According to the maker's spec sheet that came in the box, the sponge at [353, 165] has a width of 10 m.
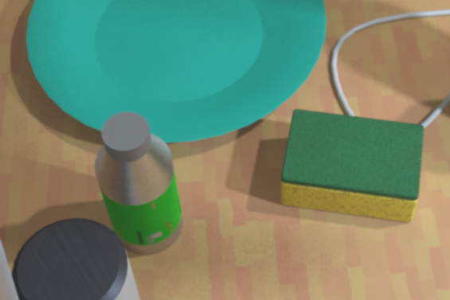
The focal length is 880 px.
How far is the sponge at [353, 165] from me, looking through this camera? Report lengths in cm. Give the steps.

10 m can't be right, so I'll go by the picture.
Real size: about 9.8 cm
Opposite edges: (284, 156), (420, 174)
Size in the image = sqrt((420 - 284)^2 + (174 - 156)^2) = 137 px
Distance = focal length * real size / size in the image = 880 * 9.8 / 137 = 62.9 cm
